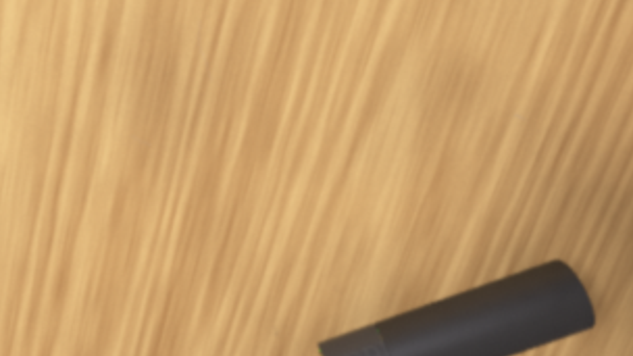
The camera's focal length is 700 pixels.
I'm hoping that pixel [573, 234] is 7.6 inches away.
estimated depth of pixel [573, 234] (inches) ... 7.7
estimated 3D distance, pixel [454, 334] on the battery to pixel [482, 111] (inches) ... 2.1
